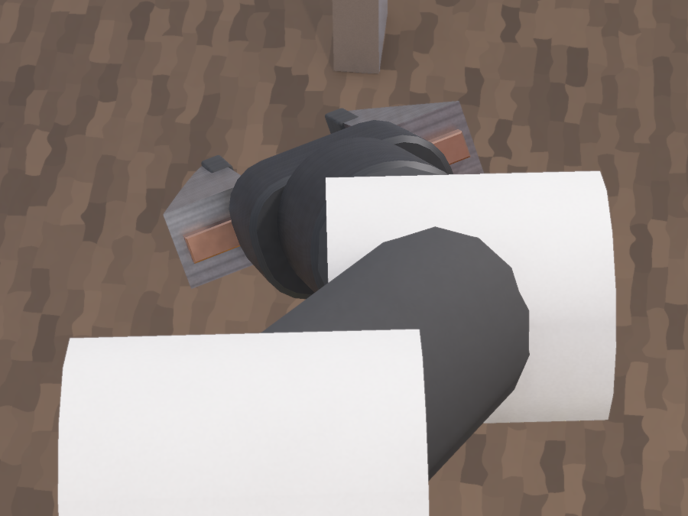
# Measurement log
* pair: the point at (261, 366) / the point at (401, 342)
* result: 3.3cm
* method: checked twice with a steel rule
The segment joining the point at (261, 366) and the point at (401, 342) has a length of 3.3cm.
